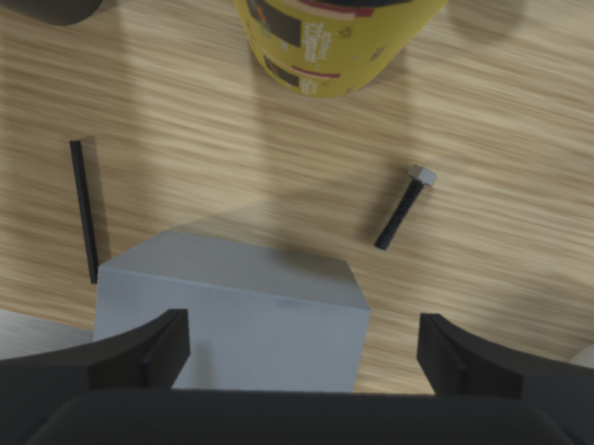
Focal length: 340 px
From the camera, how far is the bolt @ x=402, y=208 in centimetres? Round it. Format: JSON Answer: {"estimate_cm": 17}
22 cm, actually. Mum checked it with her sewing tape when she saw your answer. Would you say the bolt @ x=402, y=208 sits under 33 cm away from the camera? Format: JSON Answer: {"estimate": true}
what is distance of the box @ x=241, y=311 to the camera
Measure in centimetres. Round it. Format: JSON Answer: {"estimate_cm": 16}
